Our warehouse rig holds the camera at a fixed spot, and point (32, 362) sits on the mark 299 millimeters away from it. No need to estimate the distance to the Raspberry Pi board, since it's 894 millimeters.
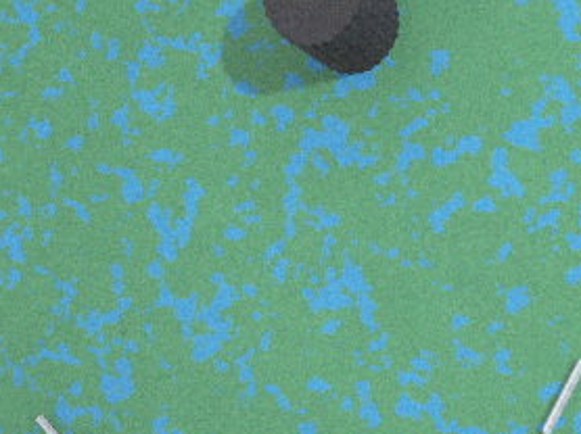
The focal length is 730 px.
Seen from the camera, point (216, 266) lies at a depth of 264 millimeters.
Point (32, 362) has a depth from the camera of 299 millimeters.
